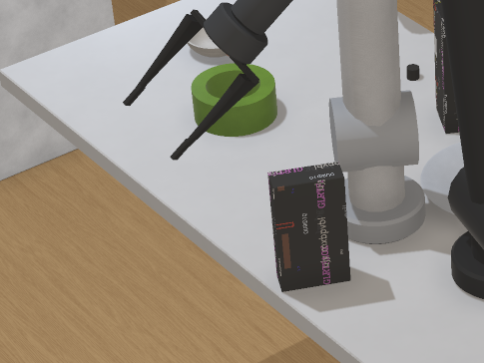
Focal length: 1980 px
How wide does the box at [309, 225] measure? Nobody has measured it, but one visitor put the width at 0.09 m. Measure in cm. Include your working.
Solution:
Depth ~ 238.3 cm
Opposite edges: (272, 230), (346, 223)
Span in the image = sqrt((346 - 272)**2 + (230 - 223)**2) = 74 px
True span = depth * span in the image / focal length = 238.3 * 74 / 1980 = 8.9 cm
